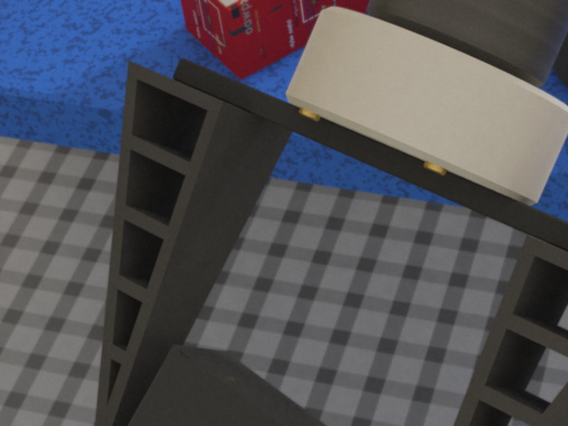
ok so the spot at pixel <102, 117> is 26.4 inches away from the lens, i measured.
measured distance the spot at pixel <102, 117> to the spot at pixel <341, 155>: 4.5 inches.
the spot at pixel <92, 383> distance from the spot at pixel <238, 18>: 44.3 inches.
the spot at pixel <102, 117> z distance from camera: 26.4 inches.
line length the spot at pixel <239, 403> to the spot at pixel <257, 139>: 3 inches.
